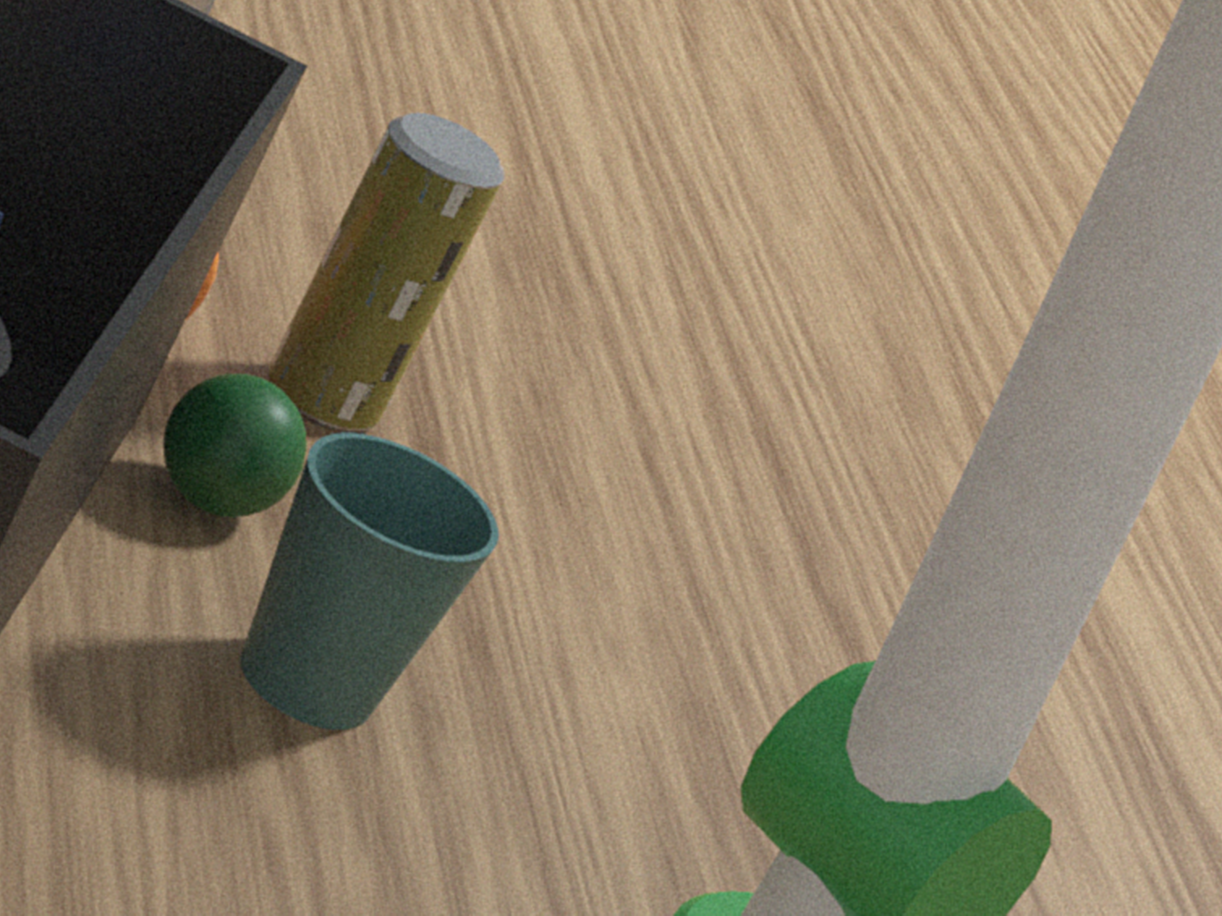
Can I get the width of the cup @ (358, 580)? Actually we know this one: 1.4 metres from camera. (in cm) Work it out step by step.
Depth = 140.0 cm (your figure)
Opposite edges: (283, 530), (428, 637)
Apparent size = sqrt((428 - 283)**2 + (637 - 530)**2) = 180 px
Focal length ~ 3780 px
Real size = depth * apparent size / focal length = 140.0 * 180 / 3780 = 6.7 cm
